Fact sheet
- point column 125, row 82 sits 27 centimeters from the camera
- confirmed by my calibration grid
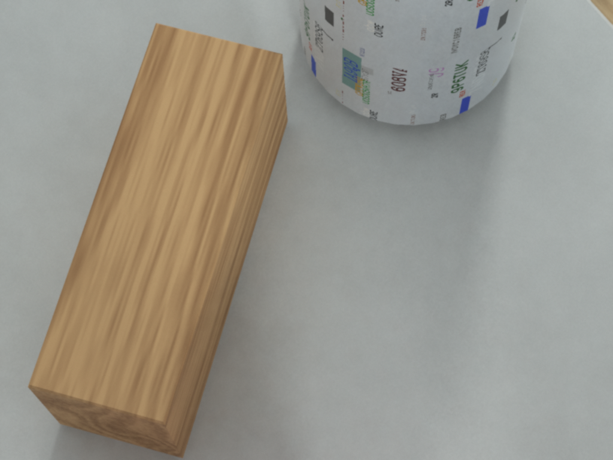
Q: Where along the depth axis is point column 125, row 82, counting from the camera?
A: 27 centimeters.
